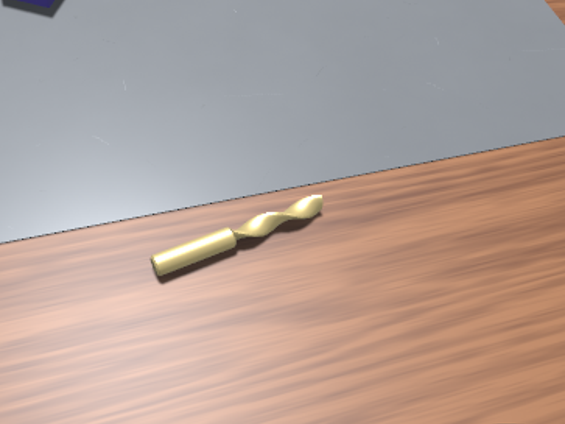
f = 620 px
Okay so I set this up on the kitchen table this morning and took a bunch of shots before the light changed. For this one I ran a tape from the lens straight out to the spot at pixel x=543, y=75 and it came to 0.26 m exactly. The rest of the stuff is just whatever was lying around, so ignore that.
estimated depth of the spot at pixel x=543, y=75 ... 0.26 m
